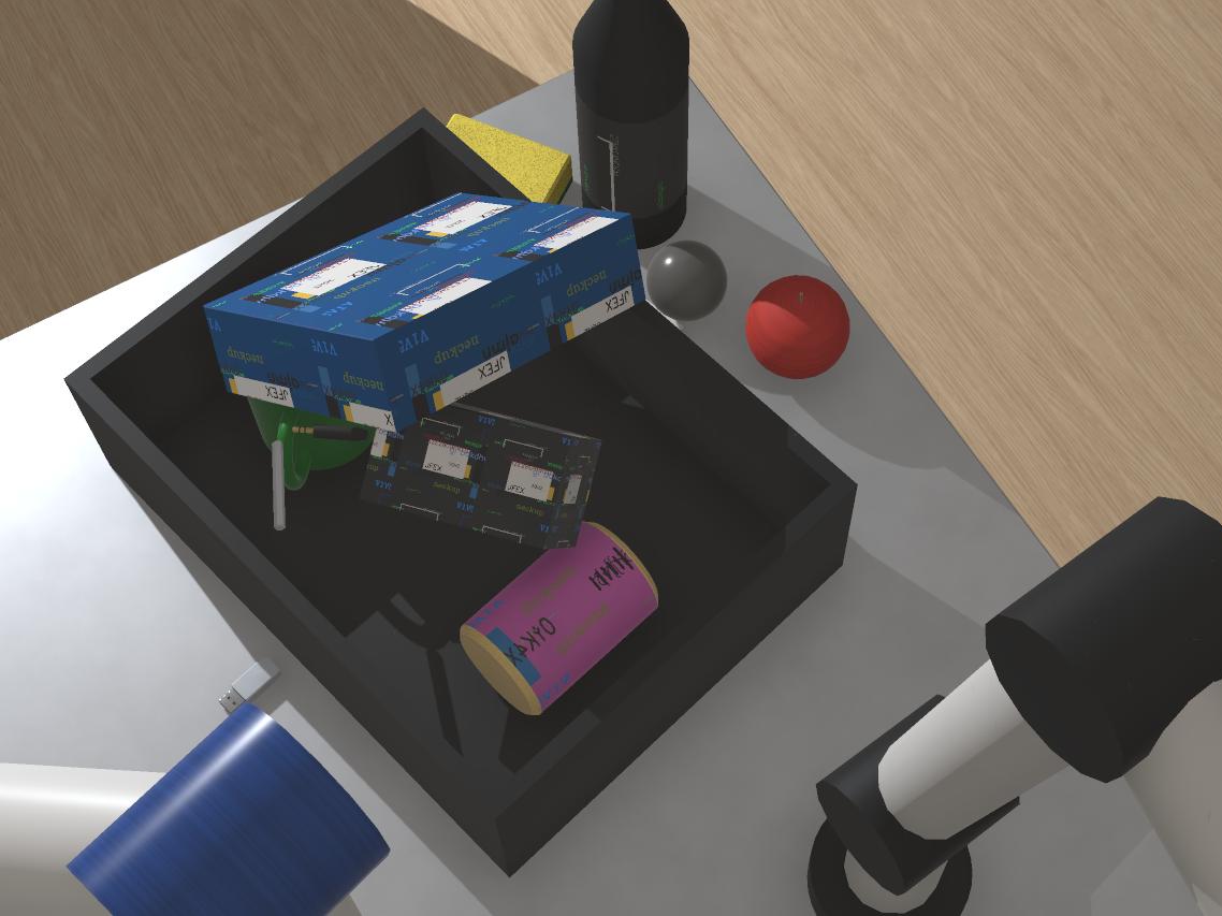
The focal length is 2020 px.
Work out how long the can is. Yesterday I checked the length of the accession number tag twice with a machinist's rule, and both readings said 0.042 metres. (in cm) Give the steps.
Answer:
Distance from the camera ≈ 126.4 cm
Endpoints: (487, 681), (633, 552)
Size in pixels = √((633 - 487)² + (681 - 552)²) = 195 px
Physical size = distance from the camera · size in pixels / focal length = 126.4 · 195 / 2020 = 12.2 cm
